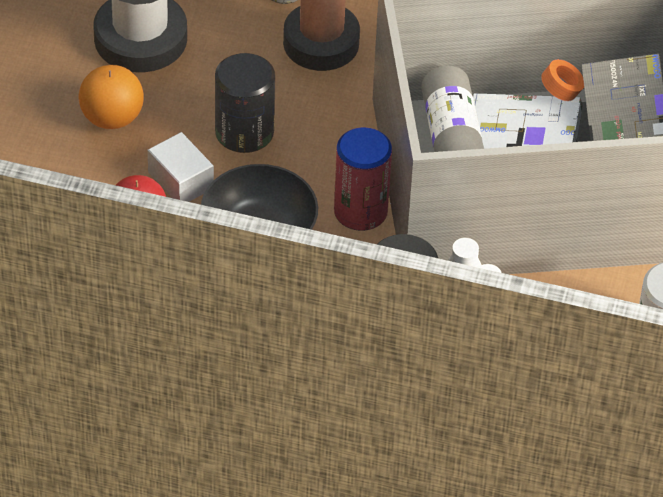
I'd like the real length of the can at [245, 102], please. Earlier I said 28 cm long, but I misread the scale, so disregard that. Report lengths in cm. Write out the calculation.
Depth ≈ 347.8 cm
Opposite edges: (245, 53), (245, 152)
Size in the image = 152 − 53 = 99 px
Focal length ≈ 2820 px
Physical size = depth × size in the image ÷ focal length = 347.8 × 99 ÷ 2820 = 12.2 cm
